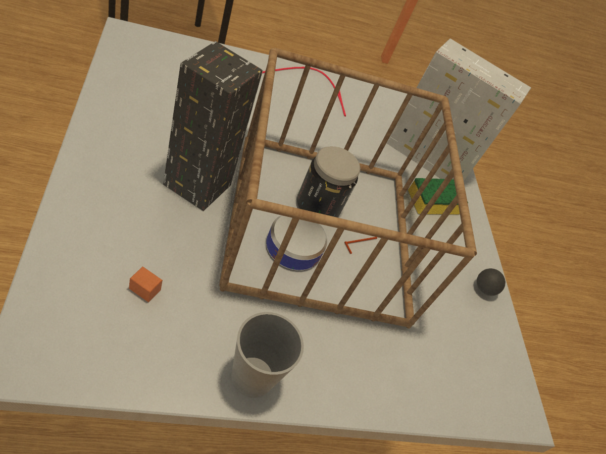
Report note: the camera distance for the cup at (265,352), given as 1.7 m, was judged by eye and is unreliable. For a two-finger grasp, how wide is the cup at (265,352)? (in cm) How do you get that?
Depth ≈ 65.3 cm
Edges: (232, 379), (292, 322)
Span in pixels = √((292 - 232)² + (379 - 322)²) = 83 px
Focal length ≈ 560 px
Actual span = depth · span in pixels / focal length = 65.3 · 83 / 560 = 9.7 cm
